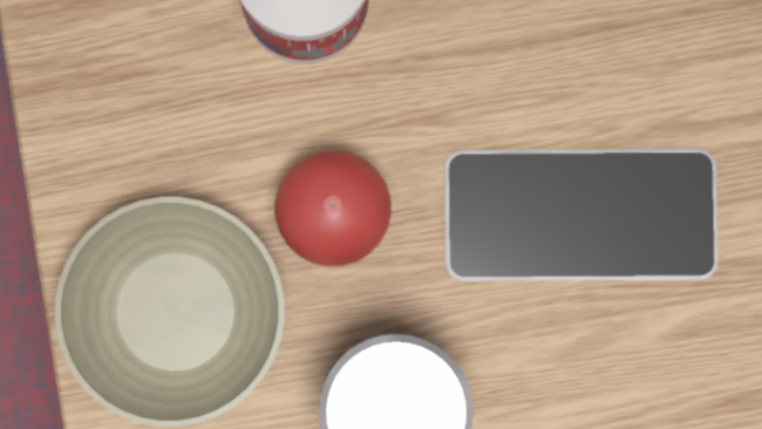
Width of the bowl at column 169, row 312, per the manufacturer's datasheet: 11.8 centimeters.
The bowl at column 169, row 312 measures 11.8 centimeters across.
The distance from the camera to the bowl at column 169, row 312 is 97.7 centimeters.
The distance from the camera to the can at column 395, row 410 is 86.8 centimeters.
